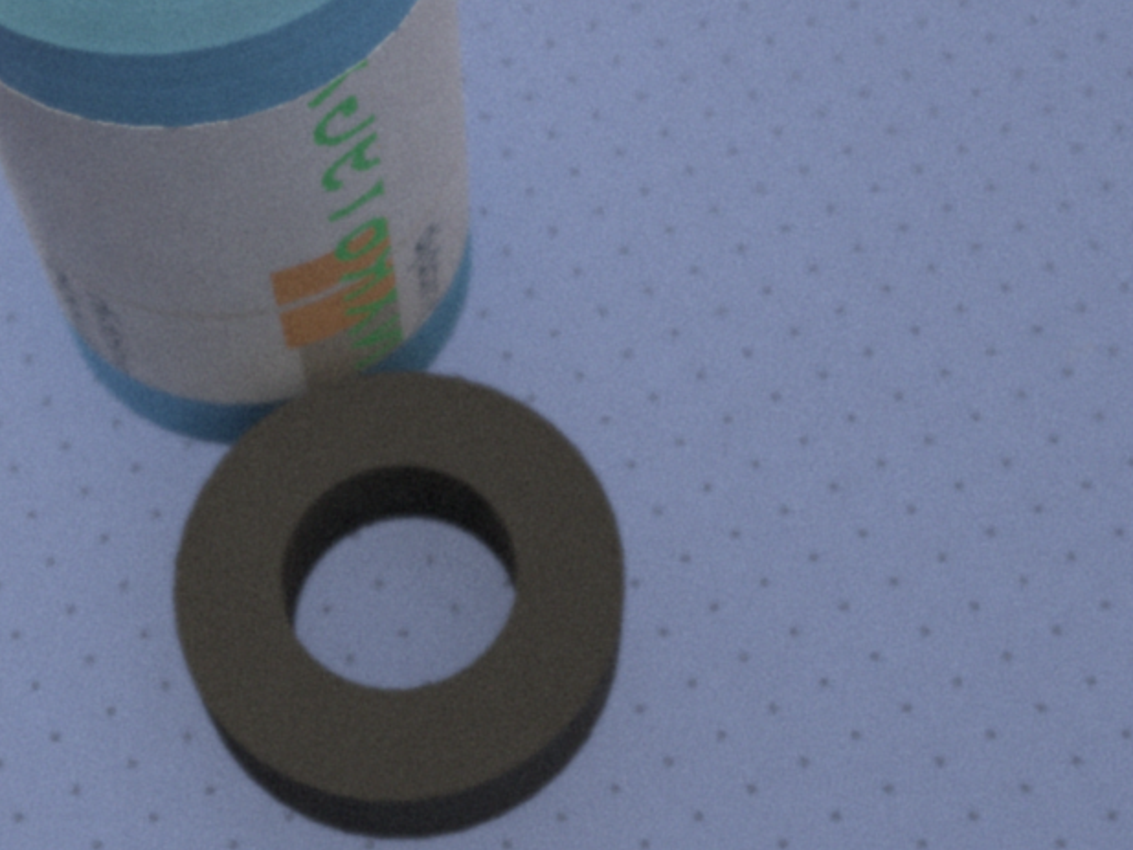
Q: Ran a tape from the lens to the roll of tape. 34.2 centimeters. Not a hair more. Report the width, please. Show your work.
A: Depth: about 34.2 cm (your figure)
Edge pixels: (173, 605), (623, 605)
Span in pixels = 623 - 173 = 450 px
Focal length: about 2070 px
Real span = depth * span in pixels / focal length = 34.2 * 450 / 2070 = 7.4 cm
